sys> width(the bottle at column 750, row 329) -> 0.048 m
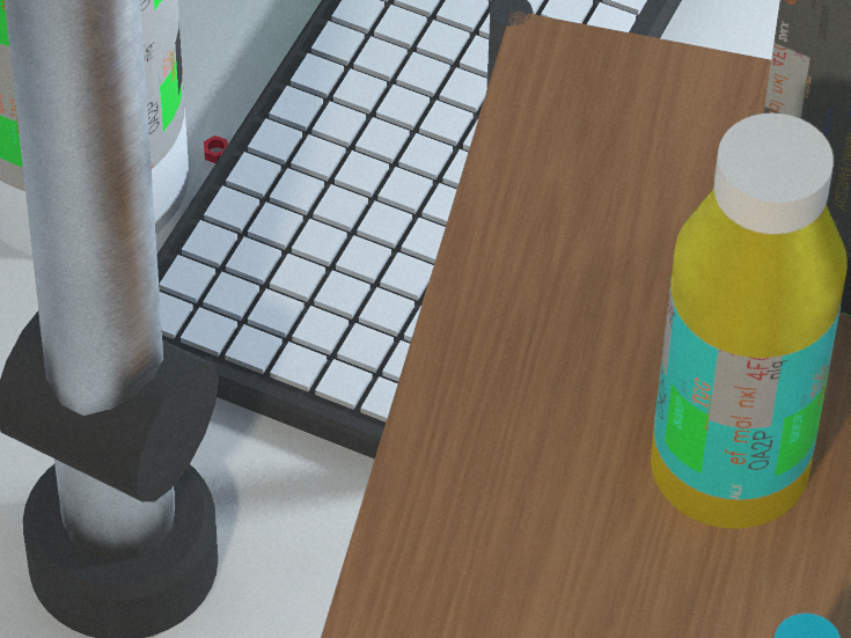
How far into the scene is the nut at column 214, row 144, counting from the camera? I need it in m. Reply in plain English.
The distance between the lens and the nut at column 214, row 144 is 1.519 m.

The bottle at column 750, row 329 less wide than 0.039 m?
No

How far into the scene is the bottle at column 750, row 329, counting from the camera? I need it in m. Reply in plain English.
The depth of the bottle at column 750, row 329 is 1.011 m.

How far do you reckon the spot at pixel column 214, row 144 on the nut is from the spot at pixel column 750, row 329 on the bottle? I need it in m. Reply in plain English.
Taking depth into account, the spot at pixel column 214, row 144 on the nut and the spot at pixel column 750, row 329 on the bottle are 0.549 m apart.

